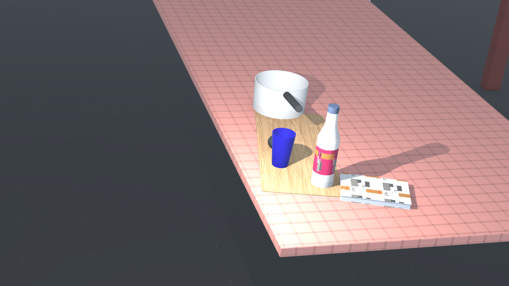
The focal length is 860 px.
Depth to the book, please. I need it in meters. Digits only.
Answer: 2.3
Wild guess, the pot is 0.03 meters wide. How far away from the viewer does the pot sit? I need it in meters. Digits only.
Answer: 2.64
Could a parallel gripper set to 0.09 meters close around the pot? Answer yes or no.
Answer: no
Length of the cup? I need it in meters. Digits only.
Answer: 0.11
